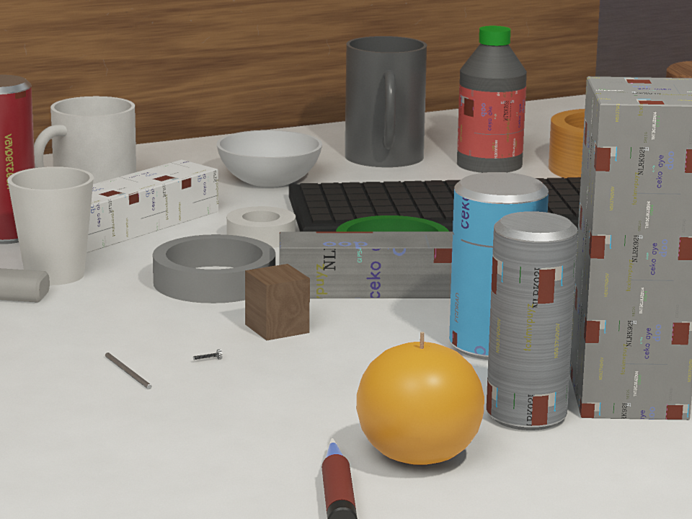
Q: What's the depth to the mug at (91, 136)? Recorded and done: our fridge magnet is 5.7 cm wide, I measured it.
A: 160.4 cm
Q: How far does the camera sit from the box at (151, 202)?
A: 153.3 cm
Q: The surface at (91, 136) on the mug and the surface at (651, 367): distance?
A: 63.3 cm
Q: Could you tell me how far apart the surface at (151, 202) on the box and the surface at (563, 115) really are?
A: 44.5 cm
